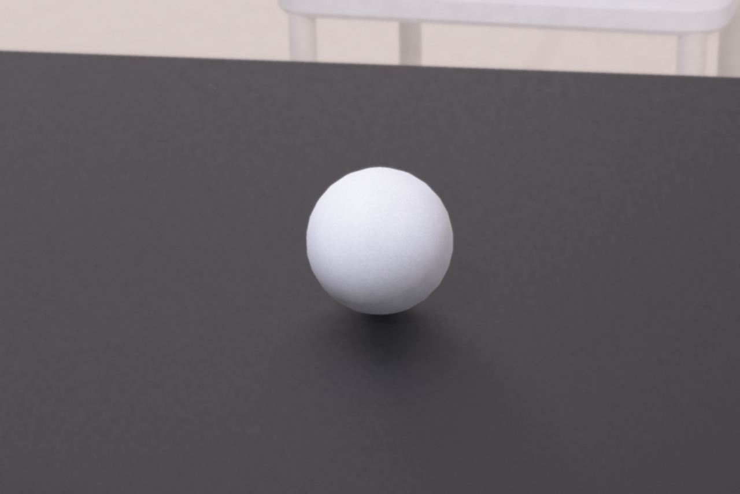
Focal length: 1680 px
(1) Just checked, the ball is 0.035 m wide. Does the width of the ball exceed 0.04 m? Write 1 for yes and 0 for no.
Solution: 0
